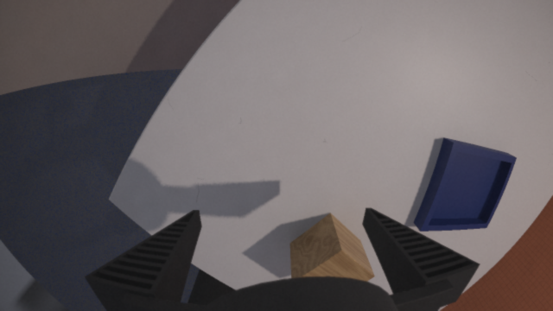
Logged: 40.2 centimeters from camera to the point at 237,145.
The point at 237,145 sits 40.2 centimeters from the camera.
